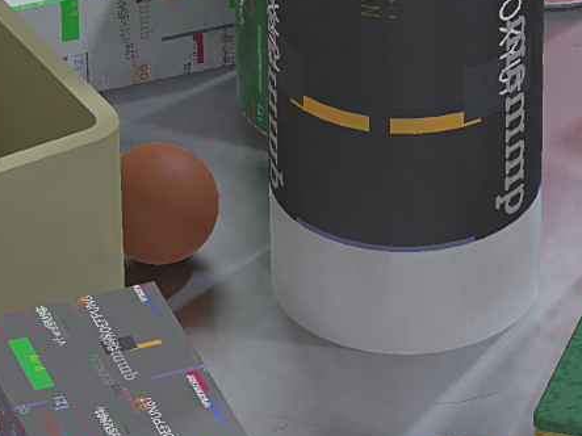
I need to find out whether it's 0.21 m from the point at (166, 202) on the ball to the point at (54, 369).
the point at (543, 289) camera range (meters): 2.04
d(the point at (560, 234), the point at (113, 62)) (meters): 0.17
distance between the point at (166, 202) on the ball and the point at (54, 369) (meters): 0.17
